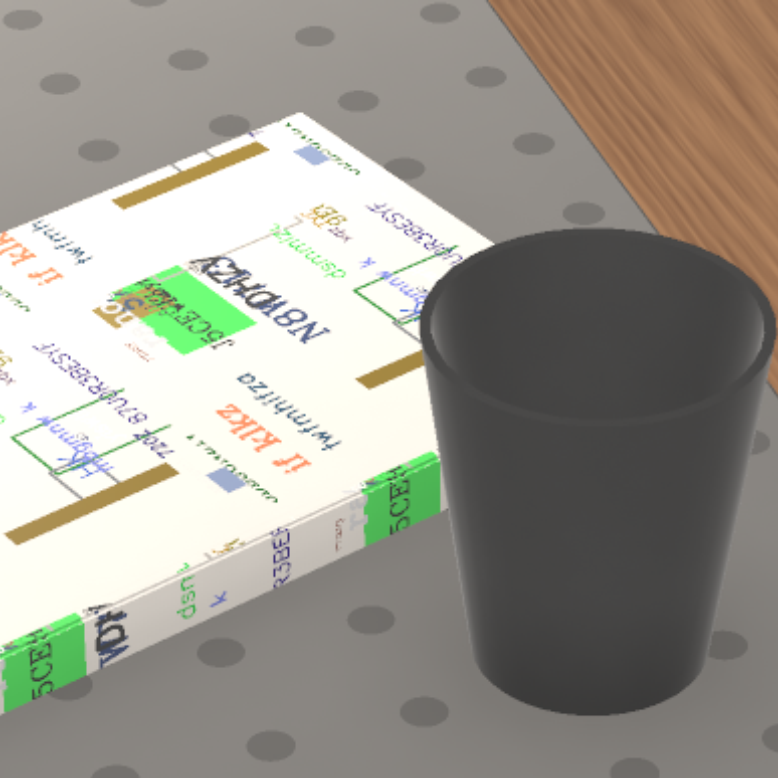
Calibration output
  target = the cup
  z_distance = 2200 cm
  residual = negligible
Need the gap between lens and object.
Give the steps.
2200 cm can't be right, so I'll go by the picture.
True span ~ 11.9 cm
Edges: (518, 698), (618, 230)
Span in pixels = sqrt((618 - 518)**2 + (698 - 230)**2) = 479 px
Focal length ~ 4920 px
Distance = focal length * true span / span in pixels = 4920 * 11.9 / 479 = 122.2 cm
